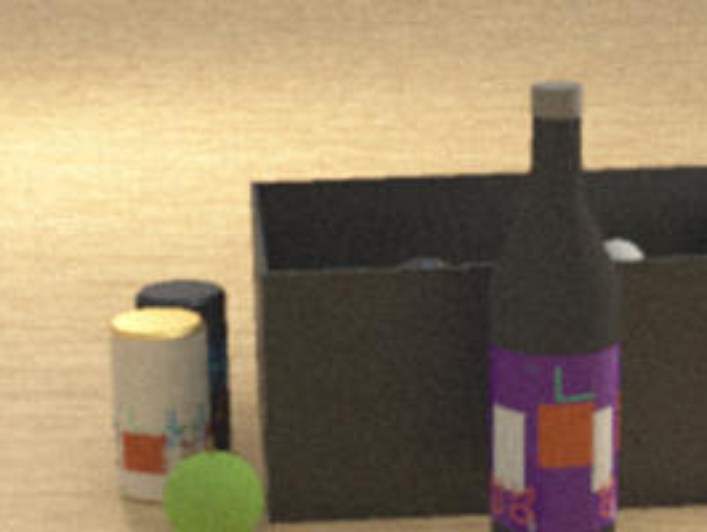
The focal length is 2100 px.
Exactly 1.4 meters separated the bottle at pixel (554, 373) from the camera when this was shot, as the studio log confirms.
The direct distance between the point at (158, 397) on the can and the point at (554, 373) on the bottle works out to 0.4 meters.
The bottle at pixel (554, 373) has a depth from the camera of 1.4 meters.
